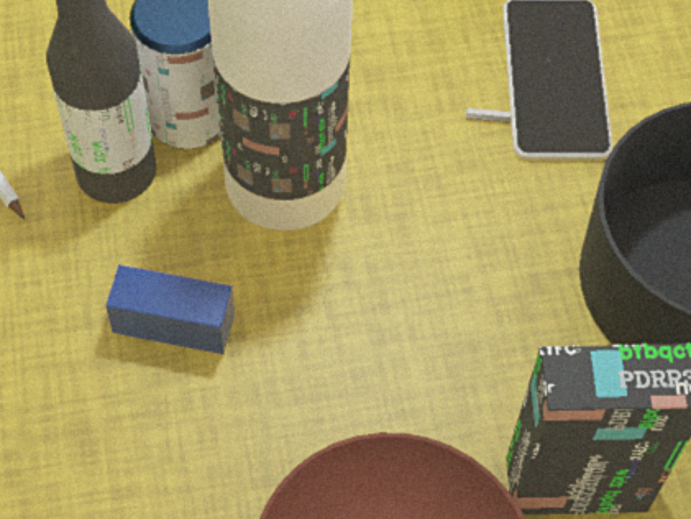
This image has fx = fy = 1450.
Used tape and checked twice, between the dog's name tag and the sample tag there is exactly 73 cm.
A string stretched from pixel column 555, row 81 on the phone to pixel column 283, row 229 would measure 23.9 cm.
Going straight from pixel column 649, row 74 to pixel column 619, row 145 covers 16.9 cm.
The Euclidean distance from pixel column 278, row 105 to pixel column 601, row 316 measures 26.6 cm.
